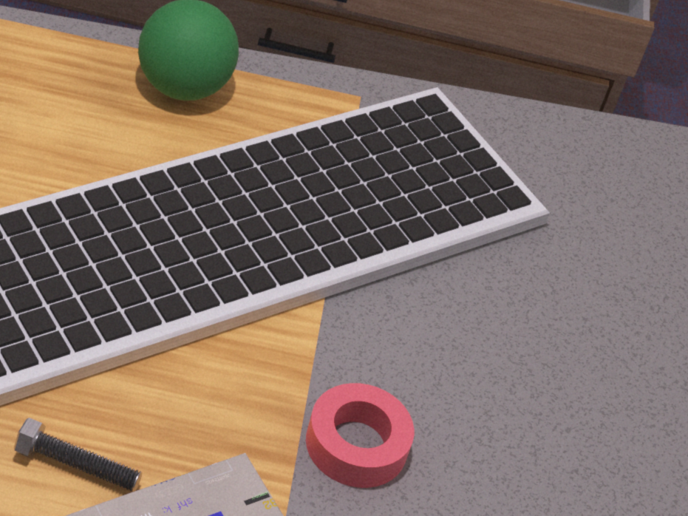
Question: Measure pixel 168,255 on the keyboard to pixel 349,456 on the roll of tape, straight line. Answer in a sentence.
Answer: The Euclidean distance from pixel 168,255 on the keyboard to pixel 349,456 on the roll of tape measures 0.17 m.

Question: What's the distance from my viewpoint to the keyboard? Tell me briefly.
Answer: The camera is separated from the keyboard by 0.923 m.

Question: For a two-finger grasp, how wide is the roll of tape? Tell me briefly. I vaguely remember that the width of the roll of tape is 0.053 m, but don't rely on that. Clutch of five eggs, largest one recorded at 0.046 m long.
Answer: Measured across, the roll of tape comes to 0.056 m.

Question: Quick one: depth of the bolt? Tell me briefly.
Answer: The bolt is at a depth of 0.819 m.

